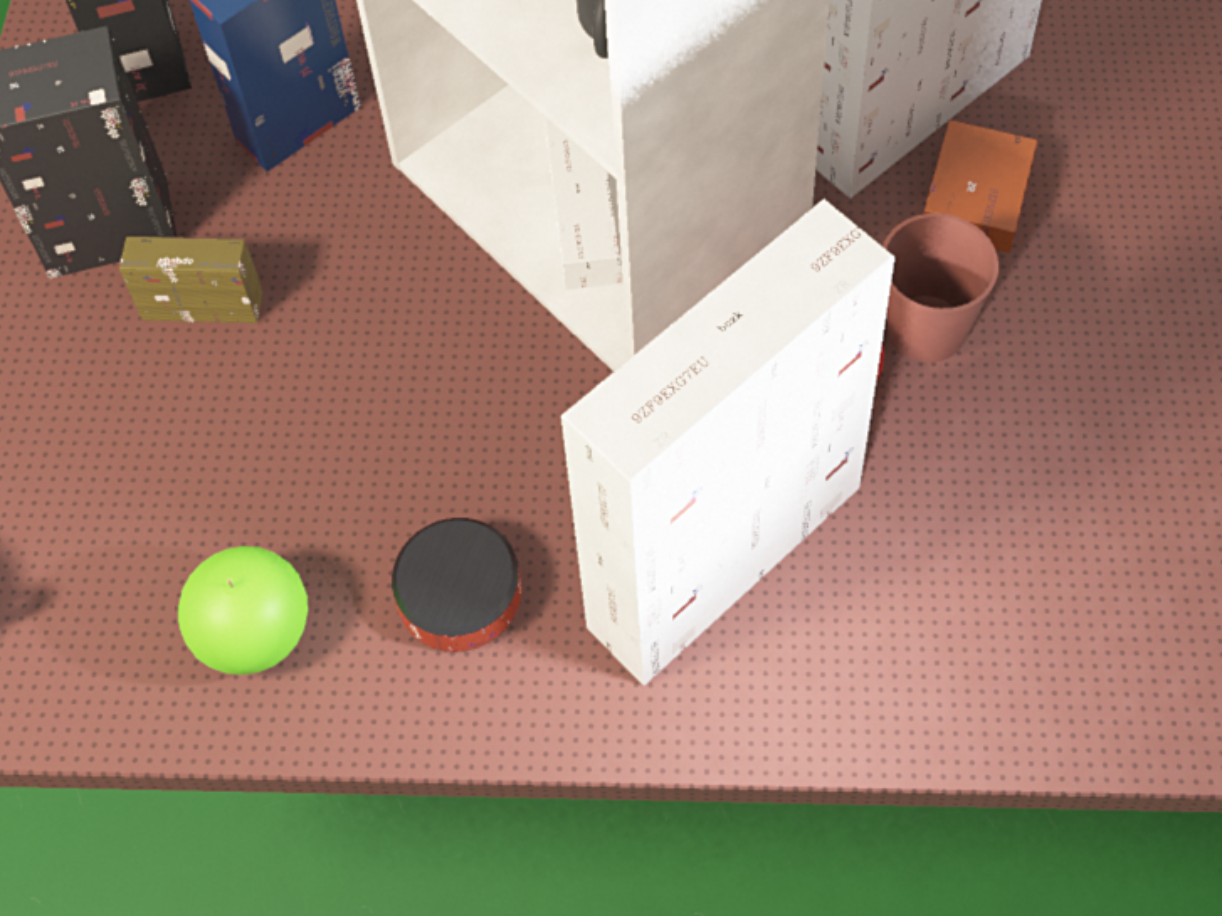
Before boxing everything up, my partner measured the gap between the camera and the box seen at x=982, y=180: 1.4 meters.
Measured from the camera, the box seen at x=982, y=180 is 1.4 meters away.
